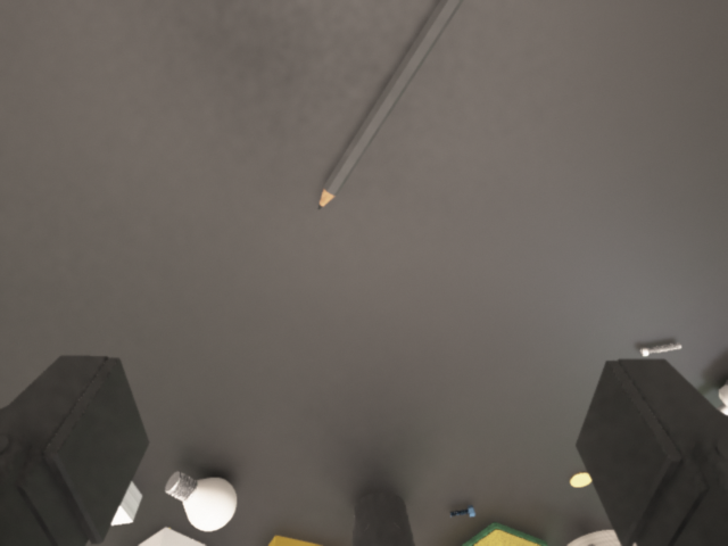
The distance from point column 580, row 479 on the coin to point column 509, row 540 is 90 mm.
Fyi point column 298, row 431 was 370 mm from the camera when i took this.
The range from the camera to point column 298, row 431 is 370 mm.
